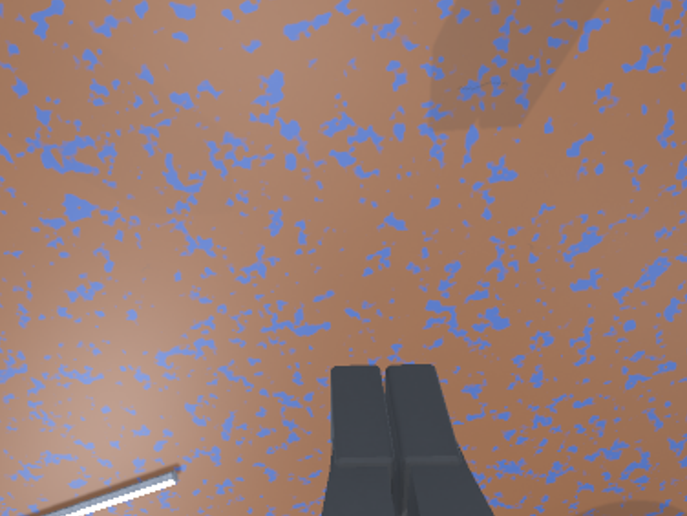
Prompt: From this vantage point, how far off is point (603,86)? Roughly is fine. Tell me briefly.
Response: 5 inches or so.

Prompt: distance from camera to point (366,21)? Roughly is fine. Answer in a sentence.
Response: The depth is 4 inches.

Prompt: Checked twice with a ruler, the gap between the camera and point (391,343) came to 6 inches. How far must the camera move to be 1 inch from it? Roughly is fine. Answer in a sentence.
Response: It works out to 5 inches.

